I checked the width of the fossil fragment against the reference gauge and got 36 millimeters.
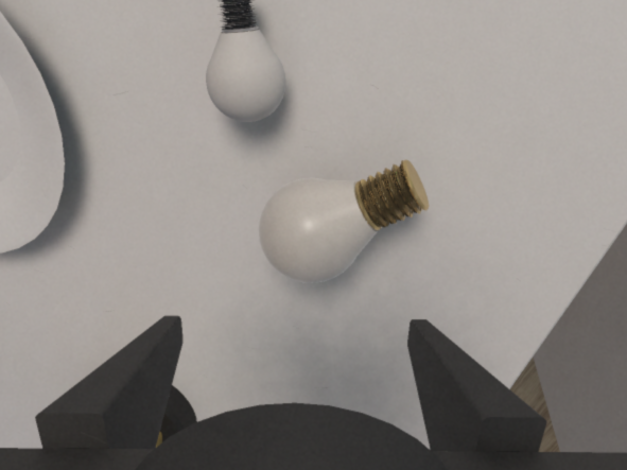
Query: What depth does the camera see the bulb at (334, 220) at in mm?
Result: 211 millimeters
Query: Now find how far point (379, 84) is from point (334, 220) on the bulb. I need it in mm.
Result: 69 millimeters
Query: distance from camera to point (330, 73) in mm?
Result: 224 millimeters
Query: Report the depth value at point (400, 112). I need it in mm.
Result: 226 millimeters
